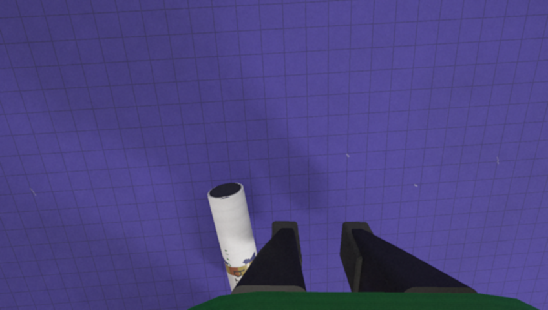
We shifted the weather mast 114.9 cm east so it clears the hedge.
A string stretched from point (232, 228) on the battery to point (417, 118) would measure 8.6 cm.
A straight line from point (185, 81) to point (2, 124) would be 7.2 cm long.
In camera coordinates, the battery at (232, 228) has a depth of 11.5 cm.
